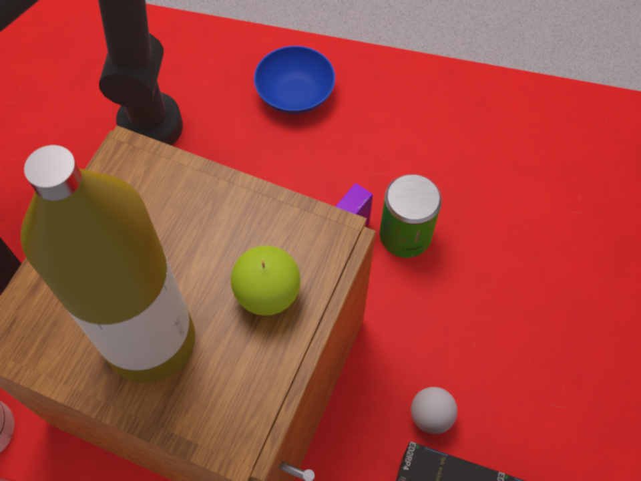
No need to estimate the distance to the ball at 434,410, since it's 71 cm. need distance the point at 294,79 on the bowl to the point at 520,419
47 cm
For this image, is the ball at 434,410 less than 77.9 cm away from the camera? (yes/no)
yes
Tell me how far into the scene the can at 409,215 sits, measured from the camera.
75.5 cm
